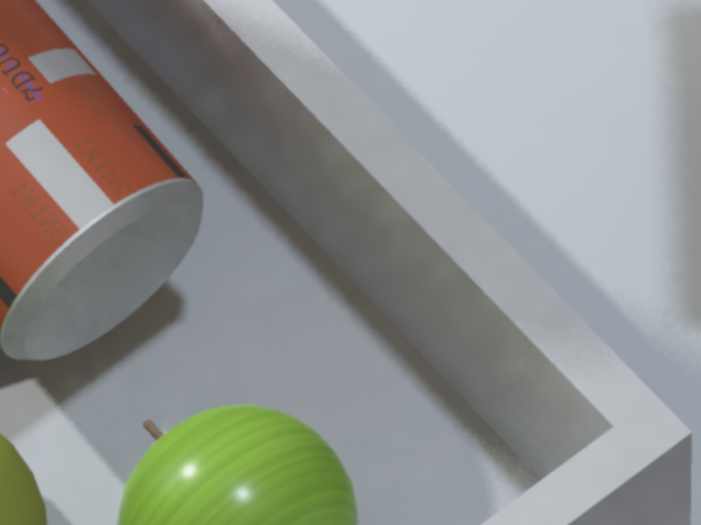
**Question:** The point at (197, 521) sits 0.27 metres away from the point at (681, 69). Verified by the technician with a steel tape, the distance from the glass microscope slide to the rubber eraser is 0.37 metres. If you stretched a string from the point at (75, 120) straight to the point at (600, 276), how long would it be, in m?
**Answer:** Approximately 0.2 metres.

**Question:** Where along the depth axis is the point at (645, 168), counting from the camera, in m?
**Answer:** Approximately 1.63 metres.

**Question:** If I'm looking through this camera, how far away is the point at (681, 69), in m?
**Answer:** Approximately 1.64 metres.

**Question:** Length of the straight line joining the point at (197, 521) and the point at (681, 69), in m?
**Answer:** 0.27 metres.

